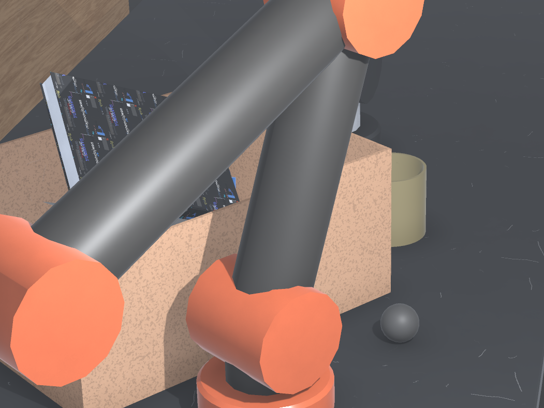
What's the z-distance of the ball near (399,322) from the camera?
159 cm
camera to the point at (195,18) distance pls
263 cm
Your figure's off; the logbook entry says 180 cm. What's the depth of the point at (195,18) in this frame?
180 cm
